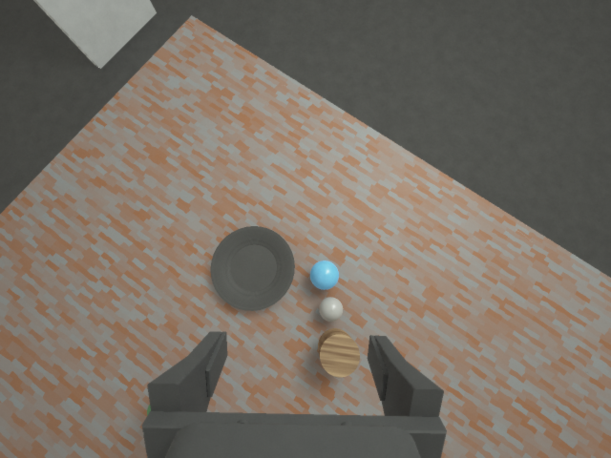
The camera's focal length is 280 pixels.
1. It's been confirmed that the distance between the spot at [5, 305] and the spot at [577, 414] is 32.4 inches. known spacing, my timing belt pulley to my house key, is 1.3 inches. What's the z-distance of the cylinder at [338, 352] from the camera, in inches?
13.8 inches
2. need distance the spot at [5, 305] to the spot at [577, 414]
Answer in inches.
32.4 inches
